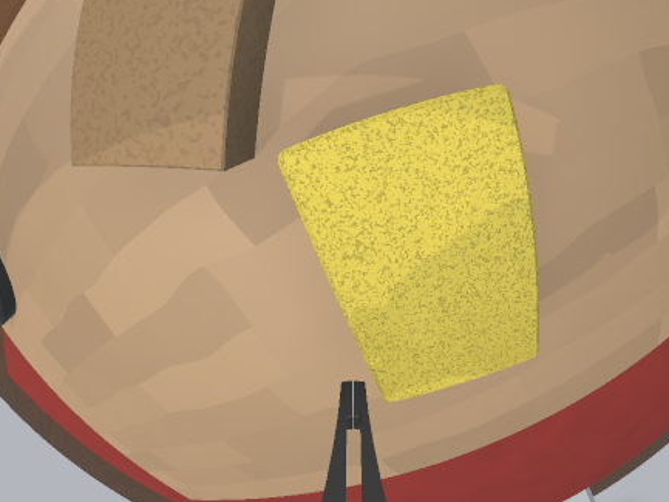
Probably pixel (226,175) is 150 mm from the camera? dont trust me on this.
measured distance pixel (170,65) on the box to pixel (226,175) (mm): 54
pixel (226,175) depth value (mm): 125
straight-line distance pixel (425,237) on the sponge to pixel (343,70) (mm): 70
